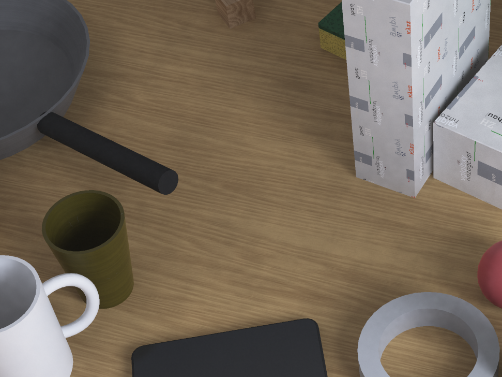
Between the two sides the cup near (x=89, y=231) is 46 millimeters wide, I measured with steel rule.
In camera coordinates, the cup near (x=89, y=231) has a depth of 756 millimeters.
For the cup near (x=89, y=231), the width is 46 millimeters.
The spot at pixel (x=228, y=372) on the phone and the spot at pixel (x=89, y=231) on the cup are 133 millimeters apart.
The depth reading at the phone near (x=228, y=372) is 713 millimeters.
